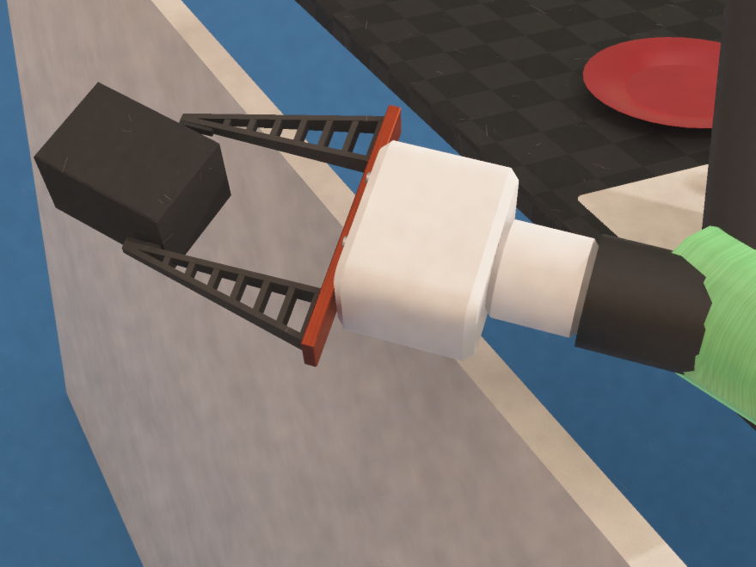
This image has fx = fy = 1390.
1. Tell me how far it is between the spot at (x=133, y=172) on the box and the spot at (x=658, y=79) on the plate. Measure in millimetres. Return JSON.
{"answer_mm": 883}
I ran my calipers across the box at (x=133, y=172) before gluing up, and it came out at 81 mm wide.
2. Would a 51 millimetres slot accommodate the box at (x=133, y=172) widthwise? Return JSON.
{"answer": false}
